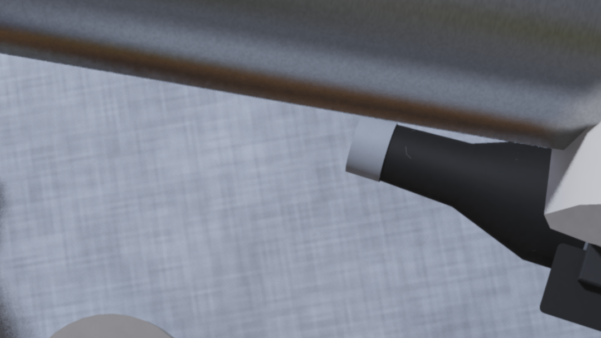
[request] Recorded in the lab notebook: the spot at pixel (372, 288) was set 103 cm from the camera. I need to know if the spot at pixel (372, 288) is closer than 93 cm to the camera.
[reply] No
